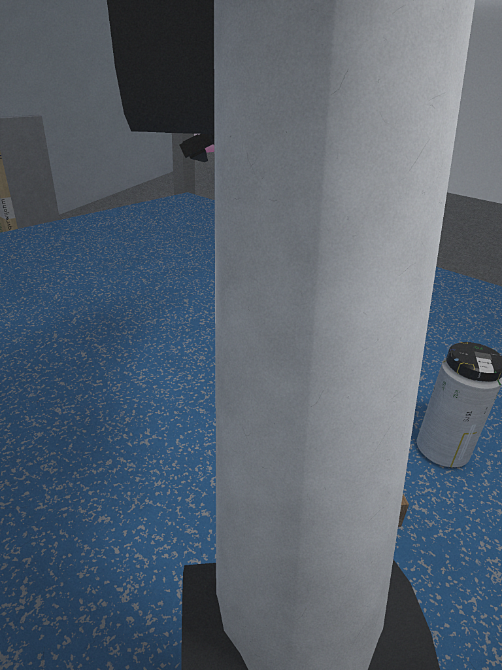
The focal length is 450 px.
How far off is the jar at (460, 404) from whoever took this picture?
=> Roughly 19 inches
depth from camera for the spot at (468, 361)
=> Roughly 18.5 inches
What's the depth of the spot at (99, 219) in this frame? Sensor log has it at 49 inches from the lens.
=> 49 inches
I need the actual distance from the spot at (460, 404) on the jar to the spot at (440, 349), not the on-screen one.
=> Roughly 11.7 inches
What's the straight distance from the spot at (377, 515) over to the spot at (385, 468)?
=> Roughly 0.8 inches
